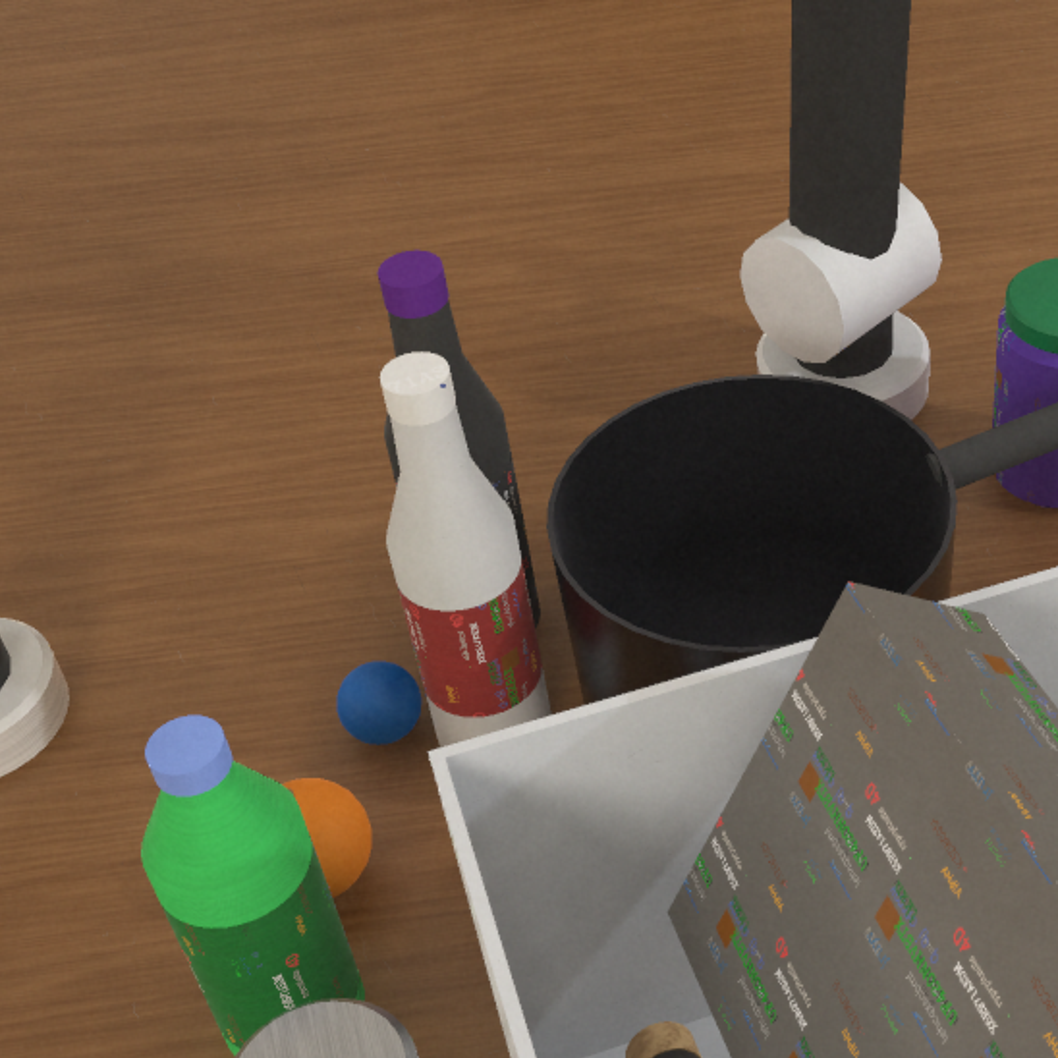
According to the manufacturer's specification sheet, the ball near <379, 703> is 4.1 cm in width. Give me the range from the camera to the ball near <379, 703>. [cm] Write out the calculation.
Actual size = 4.1 cm (as stated)
Edge pixels: (349, 732), (408, 673)
Size in pixels = √((408 − 349)² + (732 − 673)²) = 83 px
Focal length ≈ 1830 px
Depth = focal length × actual size / size in pixels = 1830 × 4.1 / 83 = 90.4 cm
